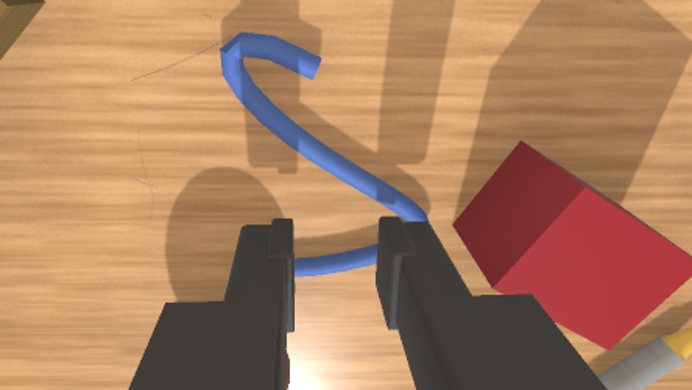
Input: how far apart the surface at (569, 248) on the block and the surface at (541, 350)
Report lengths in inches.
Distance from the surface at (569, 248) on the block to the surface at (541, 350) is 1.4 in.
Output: 1.4 in
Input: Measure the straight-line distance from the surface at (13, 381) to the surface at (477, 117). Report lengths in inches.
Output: approximately 5.6 in
